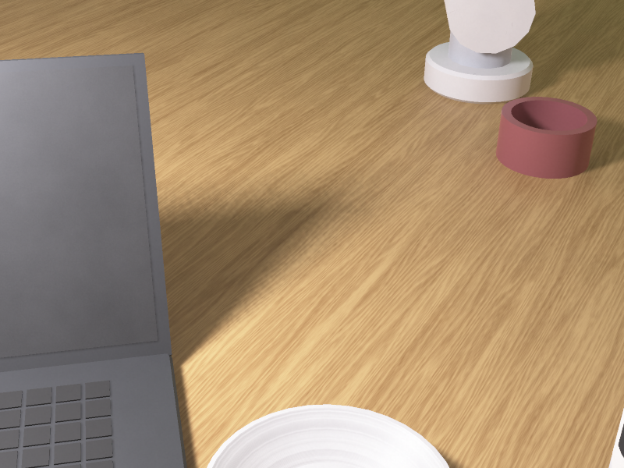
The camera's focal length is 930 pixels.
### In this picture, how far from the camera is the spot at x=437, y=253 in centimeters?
80.8 cm.

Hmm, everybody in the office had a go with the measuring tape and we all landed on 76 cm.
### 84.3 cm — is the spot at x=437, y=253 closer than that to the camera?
Yes.

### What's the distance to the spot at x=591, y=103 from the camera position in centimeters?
103.5 cm.

